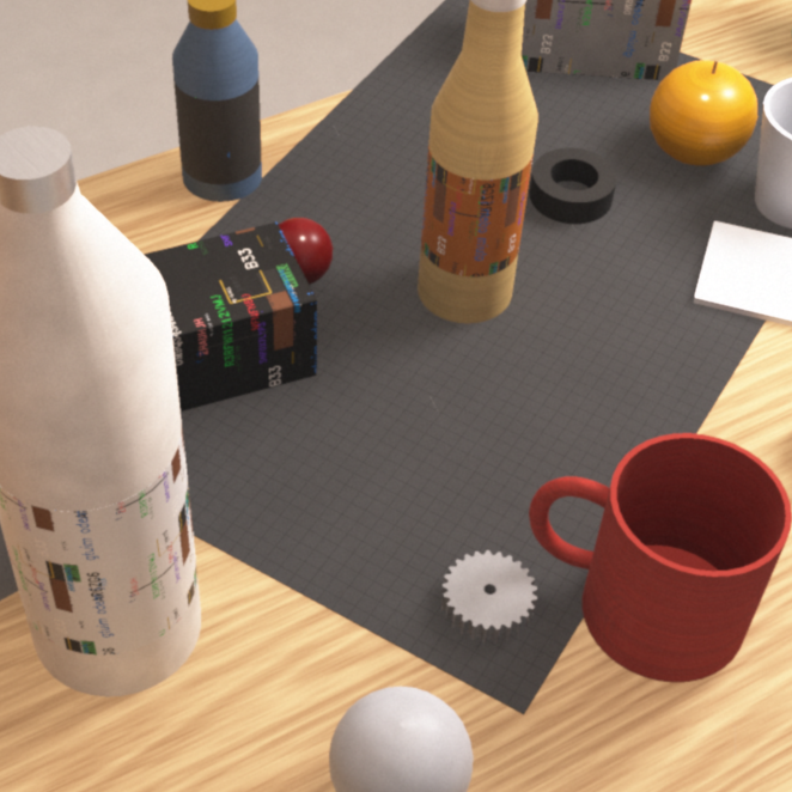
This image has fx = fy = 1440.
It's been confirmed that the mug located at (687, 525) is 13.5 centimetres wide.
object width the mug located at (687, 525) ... 13.5 centimetres.
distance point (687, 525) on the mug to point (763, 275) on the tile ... 26.2 centimetres.
